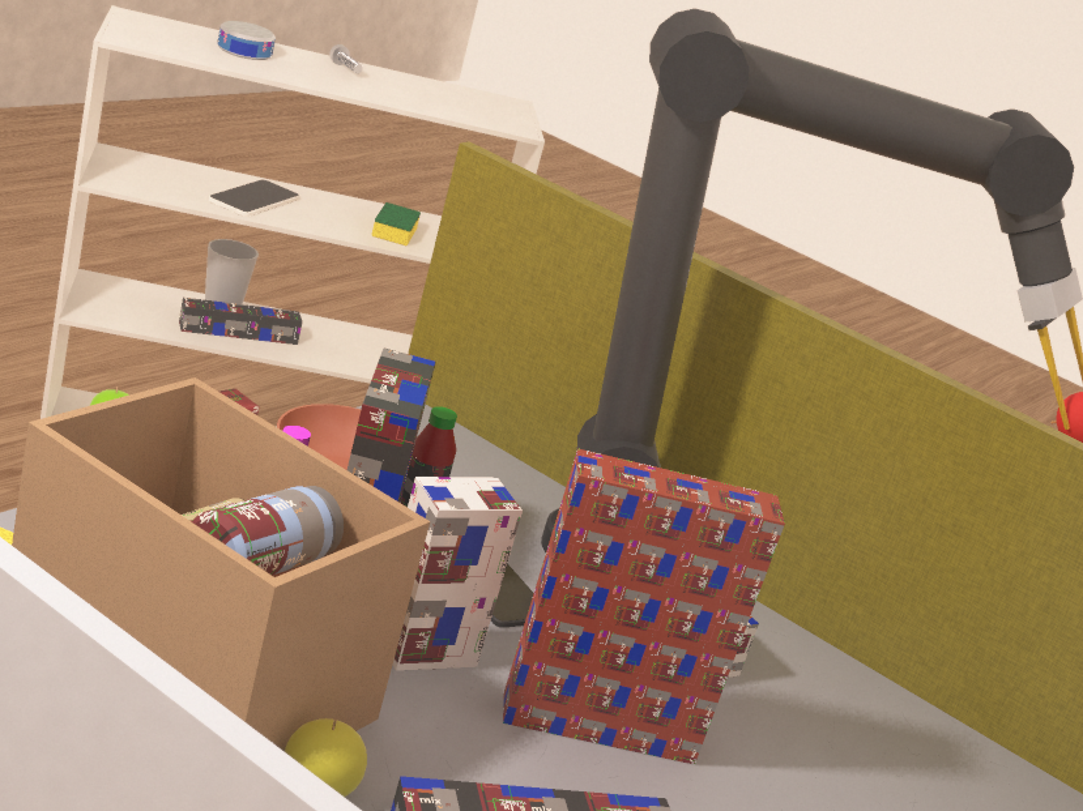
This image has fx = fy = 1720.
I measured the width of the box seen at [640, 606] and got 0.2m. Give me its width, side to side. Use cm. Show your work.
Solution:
True size ~ 20.0 cm (your figure)
Answer: 20.0 cm
